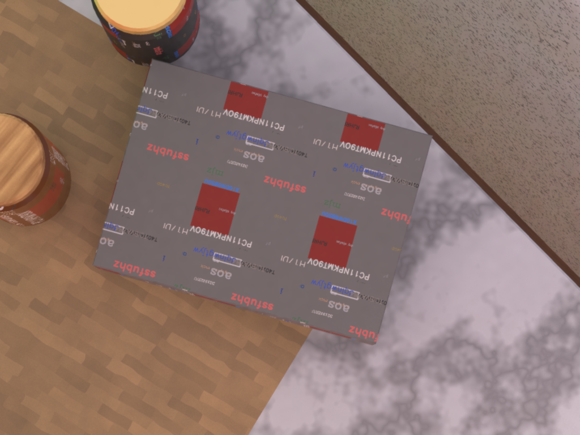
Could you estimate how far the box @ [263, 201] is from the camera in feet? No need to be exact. 4 ft
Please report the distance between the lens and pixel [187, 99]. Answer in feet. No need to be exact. 4 ft
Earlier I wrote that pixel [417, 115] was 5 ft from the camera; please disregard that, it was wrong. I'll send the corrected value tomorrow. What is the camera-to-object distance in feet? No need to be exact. 7 ft
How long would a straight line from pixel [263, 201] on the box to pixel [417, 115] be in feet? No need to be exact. 3 ft
